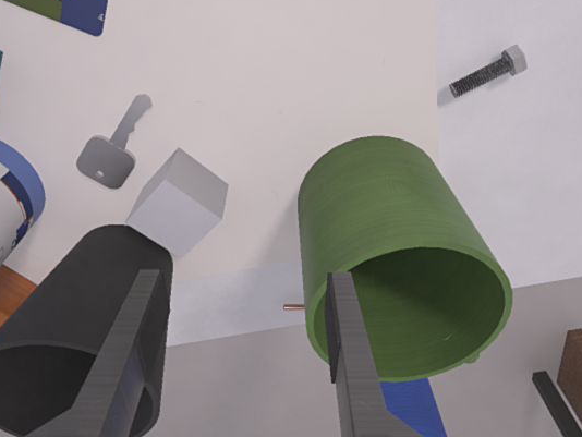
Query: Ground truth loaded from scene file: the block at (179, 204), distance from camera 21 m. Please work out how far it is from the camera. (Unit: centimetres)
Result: I think there's been a mix-up: it looks like 20.6cm, not 21 m.
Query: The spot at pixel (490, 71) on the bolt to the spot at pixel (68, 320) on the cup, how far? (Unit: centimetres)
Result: Roughly 21.9cm in a straight line.
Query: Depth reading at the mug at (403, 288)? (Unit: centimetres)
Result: Maybe 24cm.
